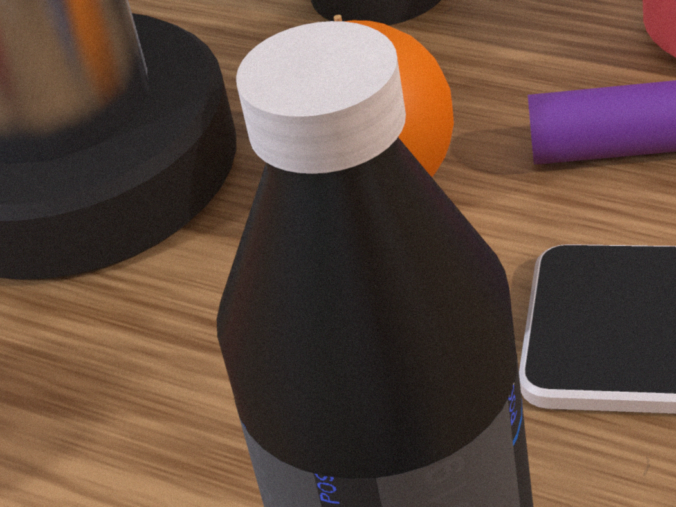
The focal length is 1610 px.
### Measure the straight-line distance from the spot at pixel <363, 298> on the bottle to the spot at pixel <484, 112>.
around 31.3 centimetres

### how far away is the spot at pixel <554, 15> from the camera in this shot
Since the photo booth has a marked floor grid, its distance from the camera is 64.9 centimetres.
64.9 centimetres

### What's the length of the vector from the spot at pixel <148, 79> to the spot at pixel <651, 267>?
around 20 centimetres

